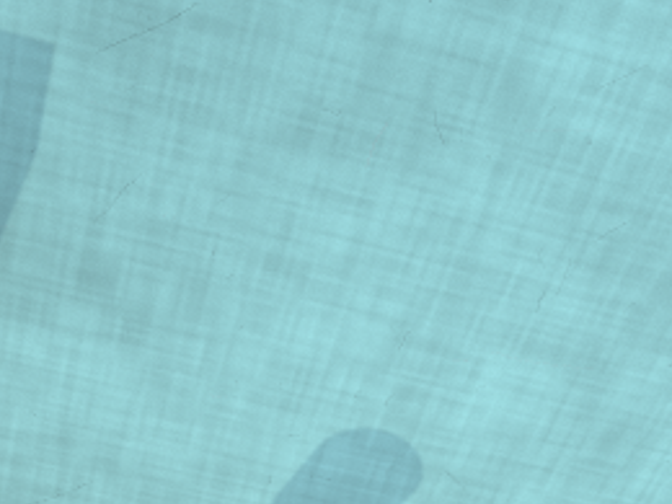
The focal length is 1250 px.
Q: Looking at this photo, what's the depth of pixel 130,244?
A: 351 mm.
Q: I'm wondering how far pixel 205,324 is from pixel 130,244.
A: 34 mm.
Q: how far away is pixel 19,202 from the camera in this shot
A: 346 mm.
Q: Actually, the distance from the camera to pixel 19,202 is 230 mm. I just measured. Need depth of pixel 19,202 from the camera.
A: 230 mm.
